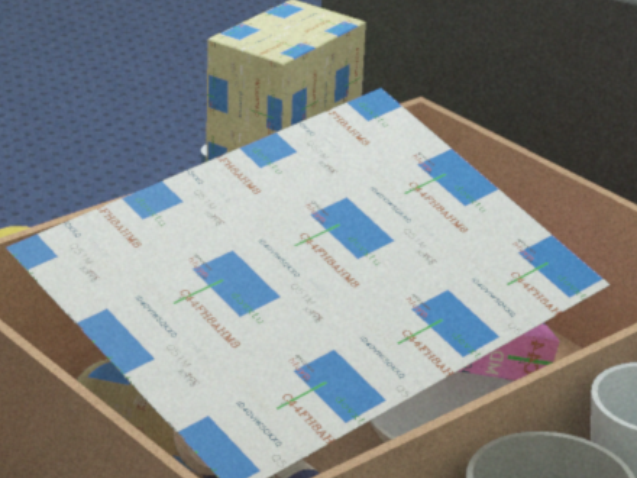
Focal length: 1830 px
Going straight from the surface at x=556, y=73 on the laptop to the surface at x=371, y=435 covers 32.6 centimetres.
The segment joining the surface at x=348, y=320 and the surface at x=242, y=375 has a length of 8 centimetres.
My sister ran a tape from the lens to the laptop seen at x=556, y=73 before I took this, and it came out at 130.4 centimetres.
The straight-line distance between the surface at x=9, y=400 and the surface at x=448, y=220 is 29.4 centimetres.
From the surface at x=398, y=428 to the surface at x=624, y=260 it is 18.5 centimetres.
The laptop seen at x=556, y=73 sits 130.4 centimetres from the camera.
